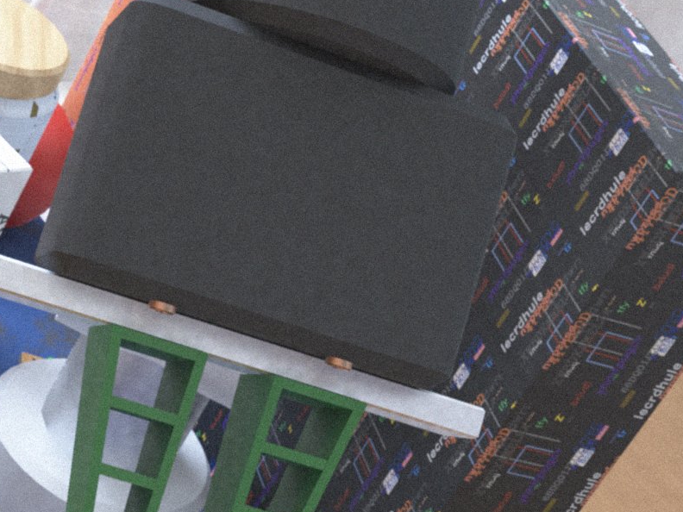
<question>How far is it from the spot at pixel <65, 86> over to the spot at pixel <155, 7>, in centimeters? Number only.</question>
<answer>77.4</answer>
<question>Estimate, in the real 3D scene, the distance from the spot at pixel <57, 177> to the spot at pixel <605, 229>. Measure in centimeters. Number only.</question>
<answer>35</answer>
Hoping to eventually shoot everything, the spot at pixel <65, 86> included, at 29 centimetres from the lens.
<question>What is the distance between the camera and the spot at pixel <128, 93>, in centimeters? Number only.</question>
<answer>32.3</answer>
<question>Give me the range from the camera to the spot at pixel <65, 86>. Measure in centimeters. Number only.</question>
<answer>108.6</answer>
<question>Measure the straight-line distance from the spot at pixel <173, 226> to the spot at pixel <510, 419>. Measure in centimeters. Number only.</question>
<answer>34</answer>
